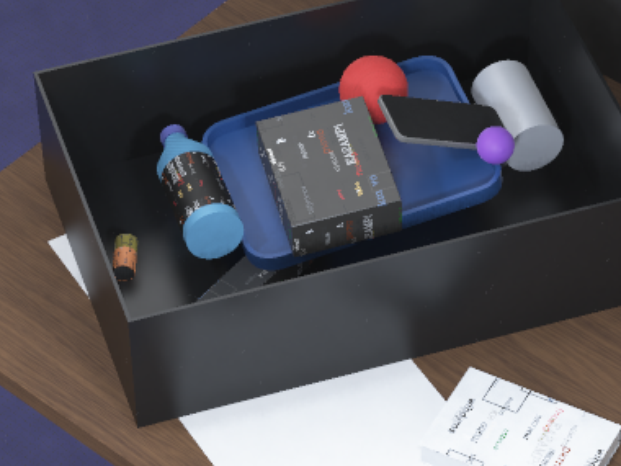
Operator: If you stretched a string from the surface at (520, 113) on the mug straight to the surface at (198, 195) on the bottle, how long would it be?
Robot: 0.39 m.
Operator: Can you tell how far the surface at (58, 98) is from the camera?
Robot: 3.47 m.
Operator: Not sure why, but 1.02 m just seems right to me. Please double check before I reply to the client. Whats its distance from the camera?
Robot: 3.47 m.
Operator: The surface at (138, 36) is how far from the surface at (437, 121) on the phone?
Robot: 1.73 m.
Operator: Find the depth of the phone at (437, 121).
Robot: 3.43 m.
